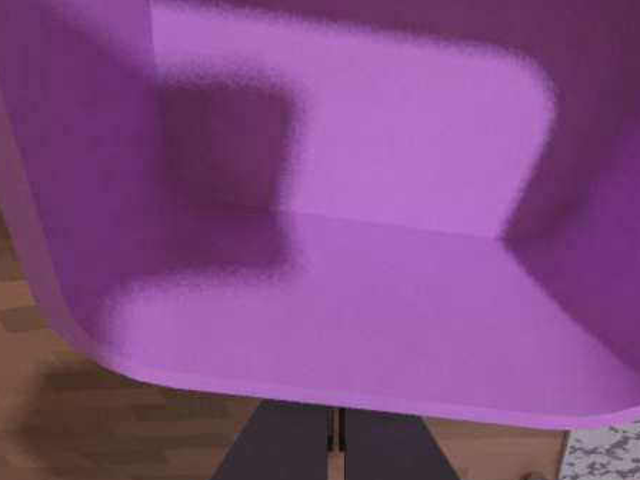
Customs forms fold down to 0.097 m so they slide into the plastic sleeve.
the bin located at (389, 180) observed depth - 0.119 m
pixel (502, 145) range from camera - 0.111 m
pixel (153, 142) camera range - 0.109 m
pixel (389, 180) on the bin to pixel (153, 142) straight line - 0.055 m
